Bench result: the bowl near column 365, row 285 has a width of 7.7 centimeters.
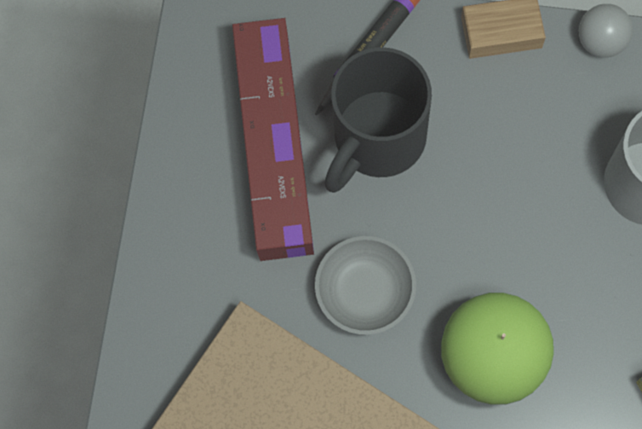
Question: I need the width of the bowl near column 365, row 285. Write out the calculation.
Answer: True size ≈ 7.7 cm (your figure)
No estimate is needed, so the answer is 7.7 cm.
